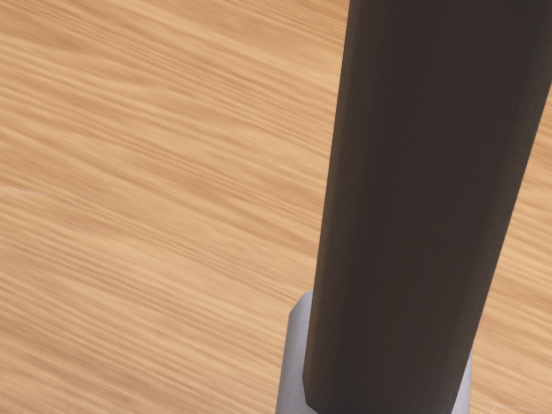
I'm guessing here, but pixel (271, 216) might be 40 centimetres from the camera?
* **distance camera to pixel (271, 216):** 86 centimetres
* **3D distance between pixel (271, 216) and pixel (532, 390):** 18 centimetres
